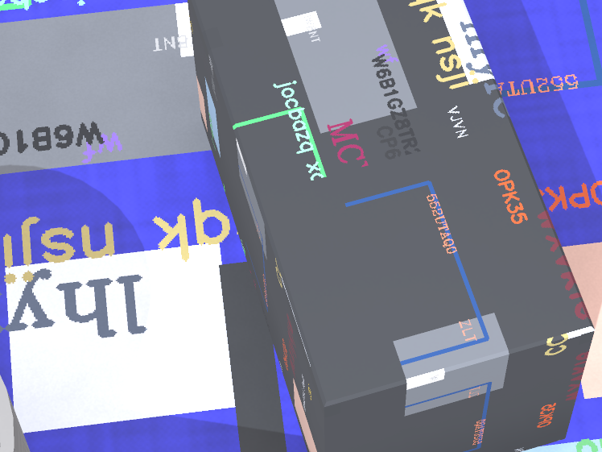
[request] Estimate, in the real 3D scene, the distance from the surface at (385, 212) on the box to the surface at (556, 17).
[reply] The vector from the surface at (385, 212) on the box to the surface at (556, 17) has a length of 13.8 cm.
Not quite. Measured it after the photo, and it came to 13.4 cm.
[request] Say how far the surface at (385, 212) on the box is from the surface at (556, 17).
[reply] The surface at (385, 212) on the box and the surface at (556, 17) are 13.4 cm apart.
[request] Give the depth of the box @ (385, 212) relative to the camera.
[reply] In camera coordinates, the box @ (385, 212) has a depth of 48 cm.
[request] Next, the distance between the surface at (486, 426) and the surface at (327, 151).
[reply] Measured point to point, the surface at (486, 426) and the surface at (327, 151) are 8 cm apart.
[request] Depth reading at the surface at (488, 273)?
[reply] Along the camera's viewing axis, the surface at (488, 273) is 47.3 cm out.
